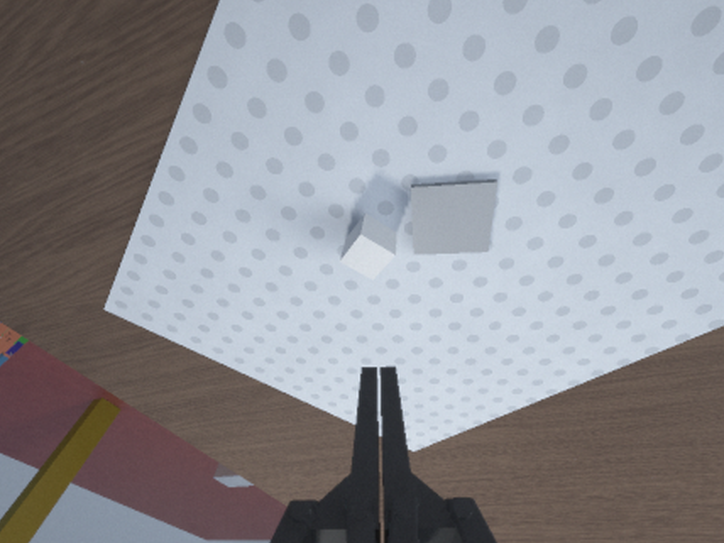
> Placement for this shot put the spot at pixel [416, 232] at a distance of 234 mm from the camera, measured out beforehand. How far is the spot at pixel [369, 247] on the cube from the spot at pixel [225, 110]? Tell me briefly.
I get 116 mm.
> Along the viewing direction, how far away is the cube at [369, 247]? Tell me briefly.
219 mm from the camera.
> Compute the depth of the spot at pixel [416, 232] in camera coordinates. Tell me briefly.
234 mm, as you mentioned.
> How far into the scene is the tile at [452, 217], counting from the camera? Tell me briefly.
223 mm from the camera.
